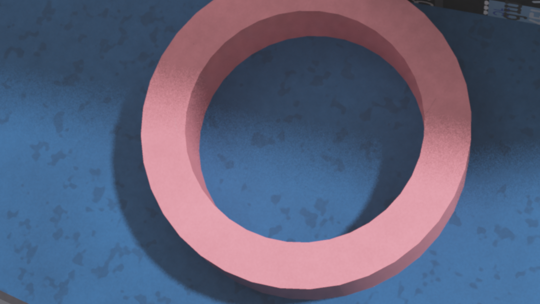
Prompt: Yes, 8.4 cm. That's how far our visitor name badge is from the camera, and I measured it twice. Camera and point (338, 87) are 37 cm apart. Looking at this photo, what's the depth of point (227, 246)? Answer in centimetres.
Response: 34

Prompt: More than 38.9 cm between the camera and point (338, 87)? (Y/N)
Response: N

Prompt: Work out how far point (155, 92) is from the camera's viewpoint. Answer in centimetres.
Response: 35.4

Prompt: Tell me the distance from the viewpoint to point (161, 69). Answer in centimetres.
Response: 35.6

